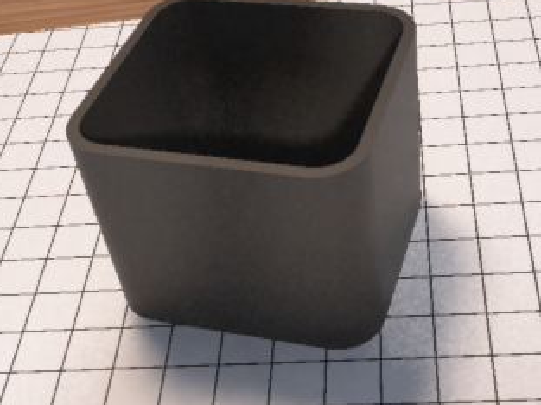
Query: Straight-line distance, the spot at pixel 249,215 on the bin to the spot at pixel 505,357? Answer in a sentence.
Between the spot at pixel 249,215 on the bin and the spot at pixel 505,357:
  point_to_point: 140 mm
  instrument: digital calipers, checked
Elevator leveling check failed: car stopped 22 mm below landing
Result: The spot at pixel 249,215 on the bin and the spot at pixel 505,357 are 140 mm apart.
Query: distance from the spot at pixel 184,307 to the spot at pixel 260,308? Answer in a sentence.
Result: A straight line from the spot at pixel 184,307 to the spot at pixel 260,308 would be 42 mm long.
